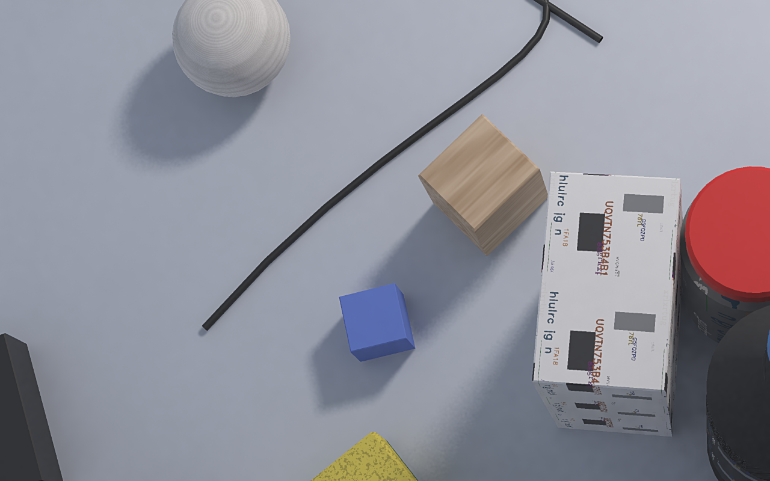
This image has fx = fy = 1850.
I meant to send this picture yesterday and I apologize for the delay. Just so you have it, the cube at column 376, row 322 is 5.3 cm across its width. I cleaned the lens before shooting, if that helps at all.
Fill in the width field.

From what you told me, 5.3 cm.

